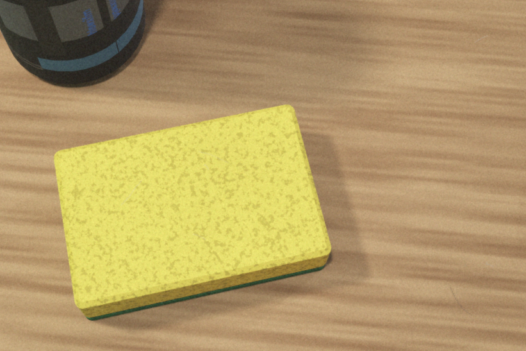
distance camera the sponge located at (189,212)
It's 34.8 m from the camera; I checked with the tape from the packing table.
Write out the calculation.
34.8 m can't be right, so I'll go by the picture.
Real size ≈ 9.8 cm
Edges: (65, 238), (313, 183)
Size in pixels = √((313 - 65)² + (238 - 183)²) = 254 px
Focal length ≈ 900 px
Distance = focal length · real size / size in pixels = 900 · 9.8 / 254 = 34.7 cm
